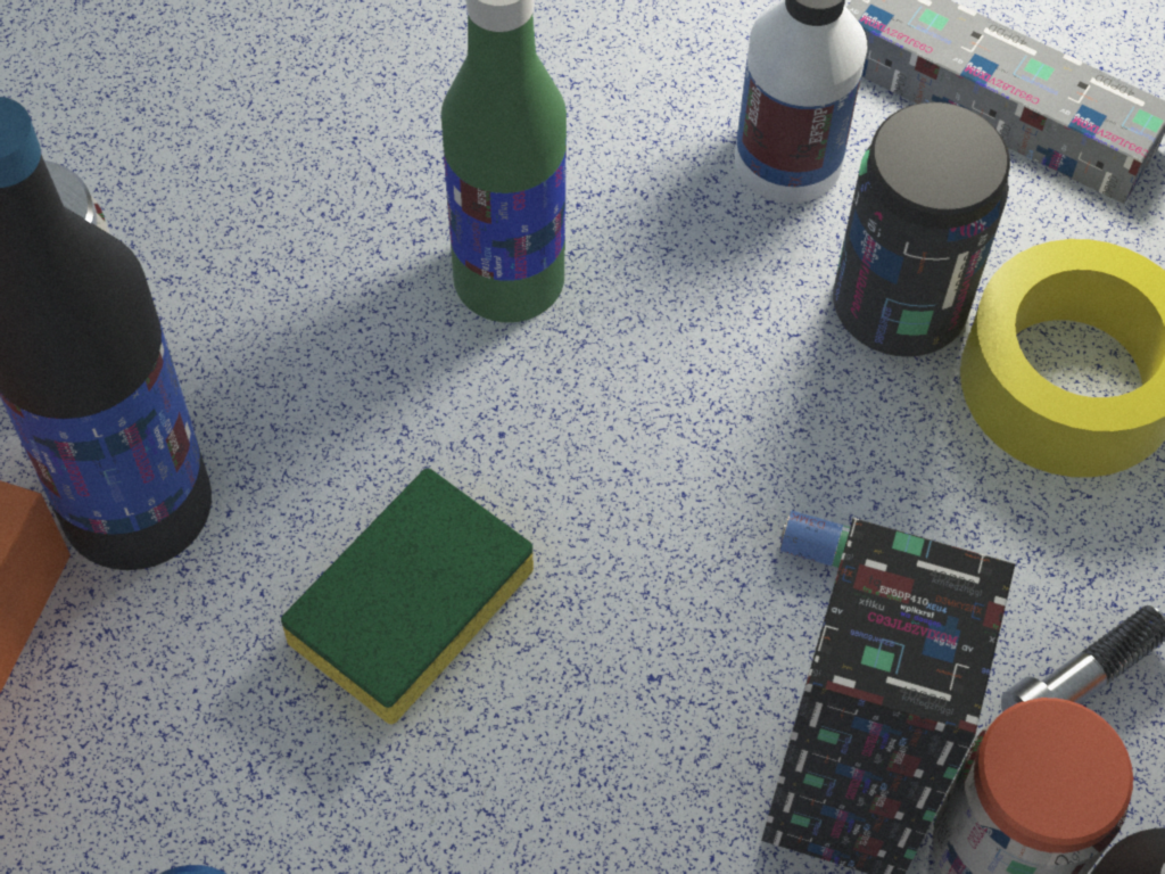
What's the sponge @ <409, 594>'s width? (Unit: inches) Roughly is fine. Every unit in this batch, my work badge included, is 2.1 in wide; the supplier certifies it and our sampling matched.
3
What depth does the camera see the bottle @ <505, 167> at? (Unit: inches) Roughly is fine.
37
